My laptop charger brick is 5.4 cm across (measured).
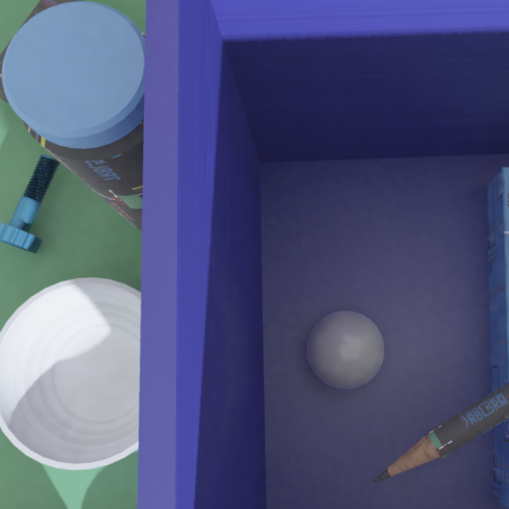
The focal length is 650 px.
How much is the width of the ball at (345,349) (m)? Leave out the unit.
0.041
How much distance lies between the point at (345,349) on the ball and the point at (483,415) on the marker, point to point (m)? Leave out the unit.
0.078
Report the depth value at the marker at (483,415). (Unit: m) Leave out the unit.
0.299
